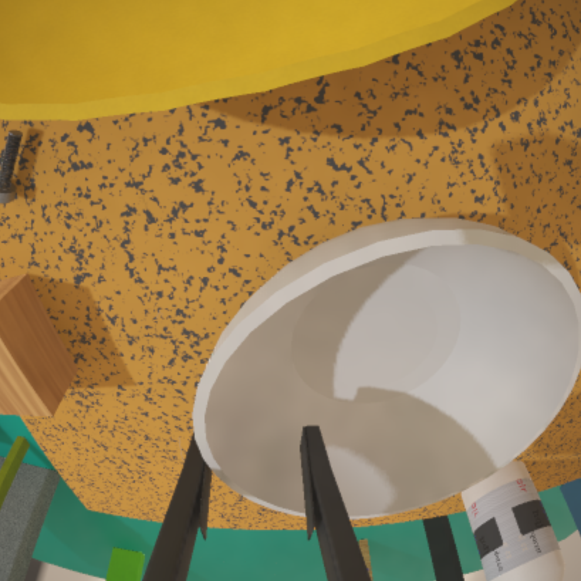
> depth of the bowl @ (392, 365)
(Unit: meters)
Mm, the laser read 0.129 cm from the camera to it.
About 0.129 m, going by the photo. Is 0.129 cm a typo?
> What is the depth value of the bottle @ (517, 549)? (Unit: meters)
Estimated at 0.14 m.
